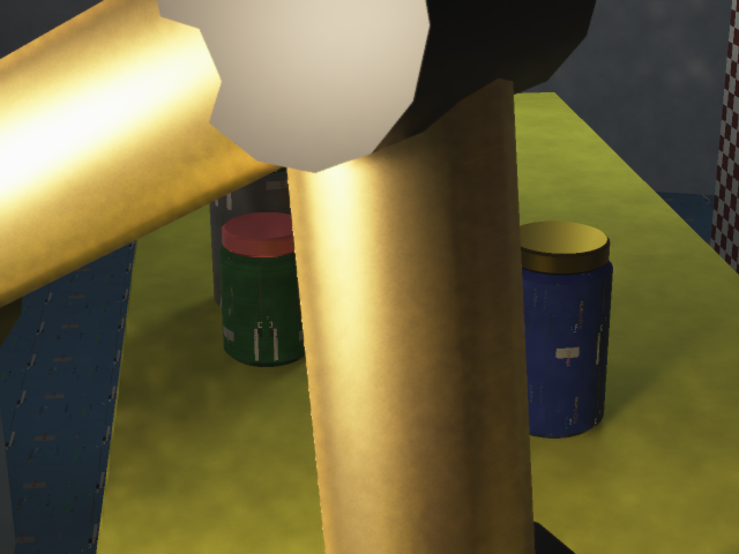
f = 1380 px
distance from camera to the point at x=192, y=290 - 120 centimeters
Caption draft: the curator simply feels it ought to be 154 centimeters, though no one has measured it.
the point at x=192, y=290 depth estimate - 120 centimeters
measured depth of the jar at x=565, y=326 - 91 centimeters
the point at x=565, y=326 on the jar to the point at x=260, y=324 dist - 25 centimeters
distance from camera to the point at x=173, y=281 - 122 centimeters
